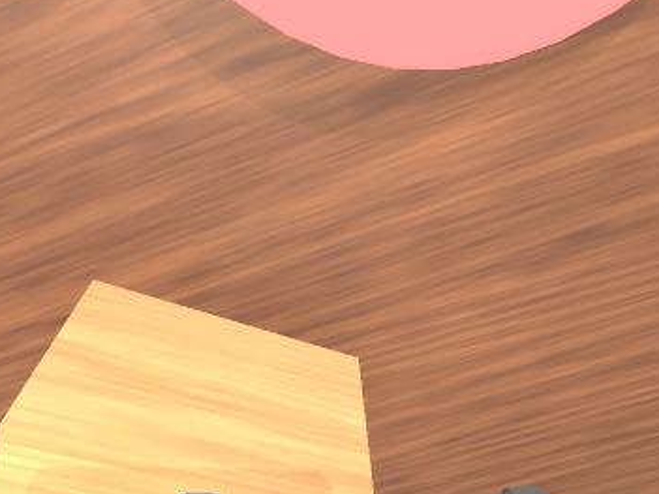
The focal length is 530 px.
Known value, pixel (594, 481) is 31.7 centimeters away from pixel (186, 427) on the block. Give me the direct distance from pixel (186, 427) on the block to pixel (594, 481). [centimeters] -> 31.7 centimeters
